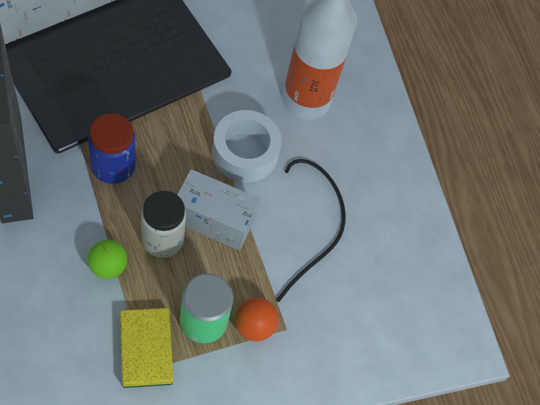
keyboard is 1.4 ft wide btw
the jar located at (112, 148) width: 0.2 ft
